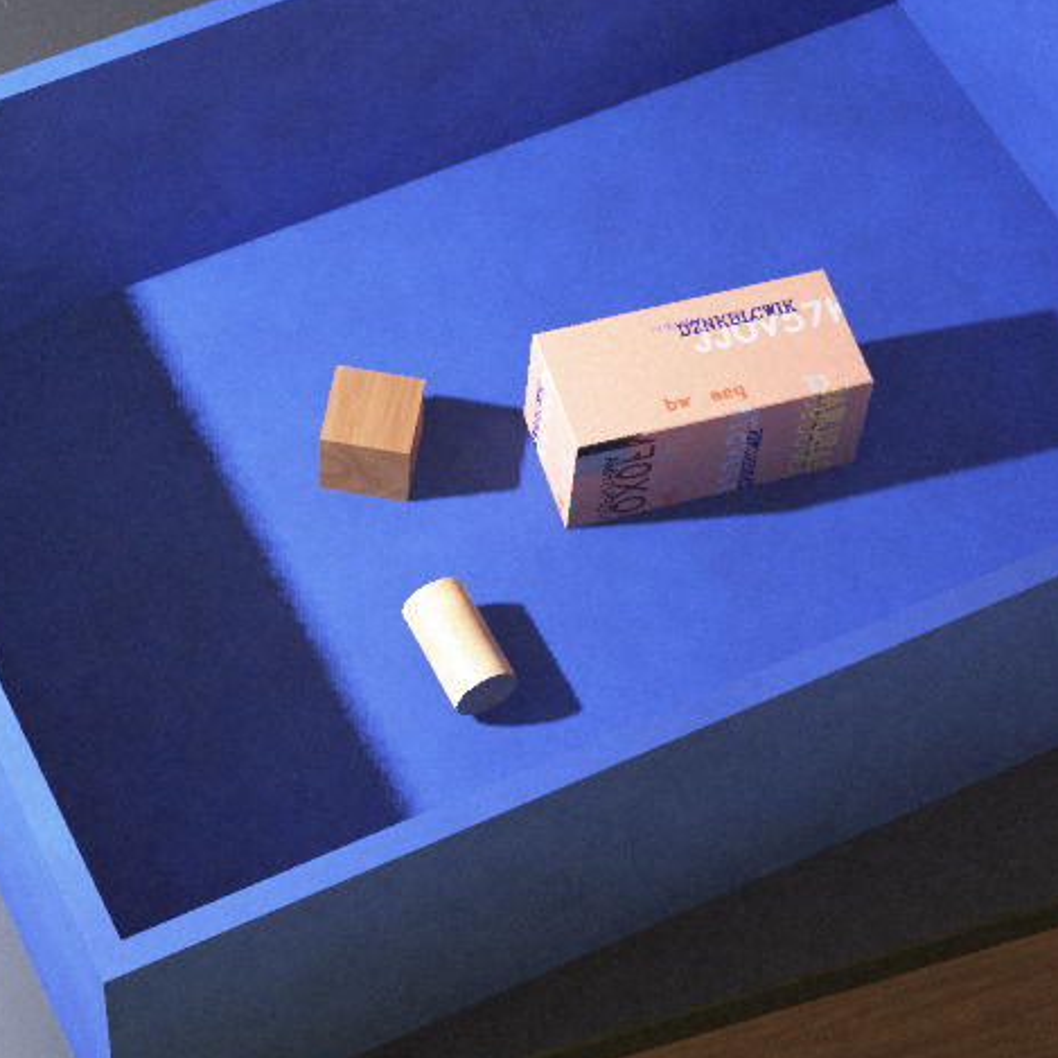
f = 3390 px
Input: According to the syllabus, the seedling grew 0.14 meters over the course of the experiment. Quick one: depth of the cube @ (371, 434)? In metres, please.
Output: The z-distance from the camera to the cube @ (371, 434) is 1.49 meters.
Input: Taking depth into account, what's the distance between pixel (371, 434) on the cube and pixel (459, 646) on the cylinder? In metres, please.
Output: Between pixel (371, 434) on the cube and pixel (459, 646) on the cylinder, the distance is 0.11 meters.
